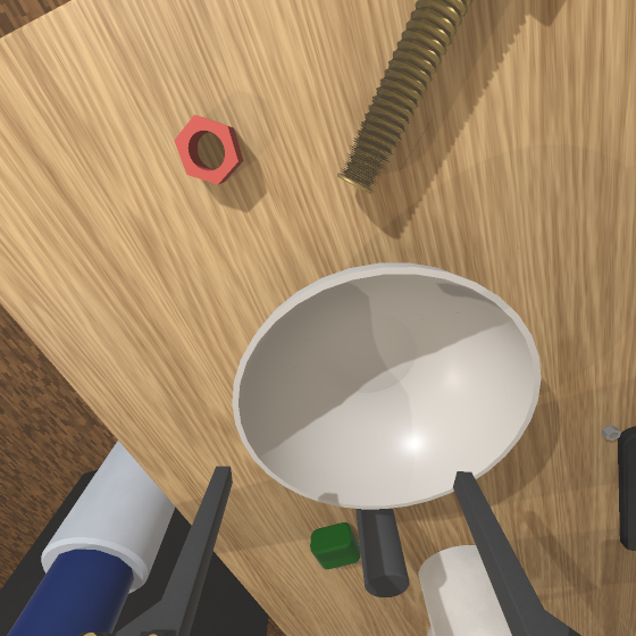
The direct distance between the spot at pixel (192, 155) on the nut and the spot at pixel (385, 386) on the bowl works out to 6.9 inches.
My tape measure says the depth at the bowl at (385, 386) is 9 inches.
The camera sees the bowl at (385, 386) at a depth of 9 inches.
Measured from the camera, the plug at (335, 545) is 11.1 inches away.
